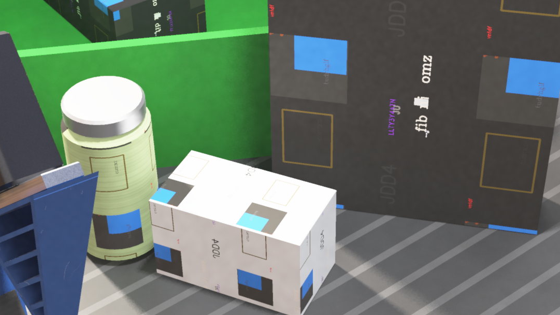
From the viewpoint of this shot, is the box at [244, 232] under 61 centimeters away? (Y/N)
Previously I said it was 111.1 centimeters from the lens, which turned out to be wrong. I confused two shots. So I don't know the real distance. N.
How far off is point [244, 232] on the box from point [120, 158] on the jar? 10.2 centimeters.
